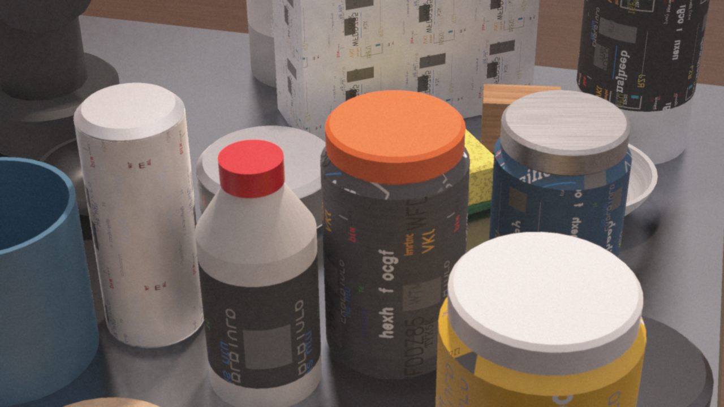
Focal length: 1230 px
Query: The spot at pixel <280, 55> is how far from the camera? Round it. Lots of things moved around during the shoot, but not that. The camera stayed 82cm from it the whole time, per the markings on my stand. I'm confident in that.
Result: 82cm
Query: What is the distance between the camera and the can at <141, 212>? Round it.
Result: around 59cm
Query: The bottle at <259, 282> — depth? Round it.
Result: around 56cm
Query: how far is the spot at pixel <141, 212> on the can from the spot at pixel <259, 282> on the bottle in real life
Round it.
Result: around 7cm
